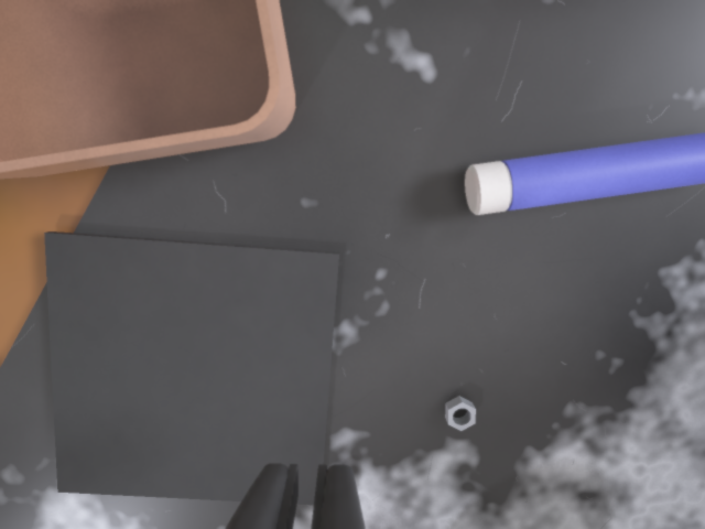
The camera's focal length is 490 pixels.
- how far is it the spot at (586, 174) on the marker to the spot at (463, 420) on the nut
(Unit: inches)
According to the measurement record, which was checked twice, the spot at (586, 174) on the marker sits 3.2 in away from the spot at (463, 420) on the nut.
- Straight-line distance, the spot at (586, 174) on the marker to the spot at (463, 420) on the nut: 3.2 in.
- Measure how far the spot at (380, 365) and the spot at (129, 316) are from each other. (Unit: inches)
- Straight-line distance, the spot at (380, 365) to the spot at (129, 316): 3 in.
